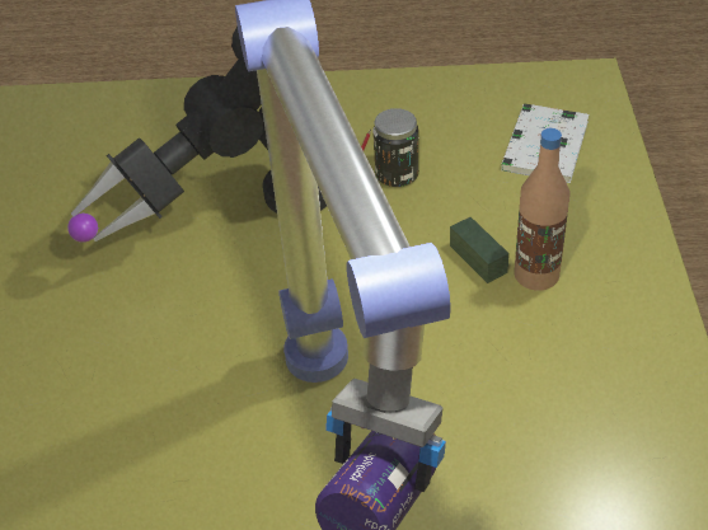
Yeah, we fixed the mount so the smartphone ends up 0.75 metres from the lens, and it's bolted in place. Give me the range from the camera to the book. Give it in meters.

1.94 metres

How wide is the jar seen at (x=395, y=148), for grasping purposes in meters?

0.08 metres

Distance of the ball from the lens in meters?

1.63 metres

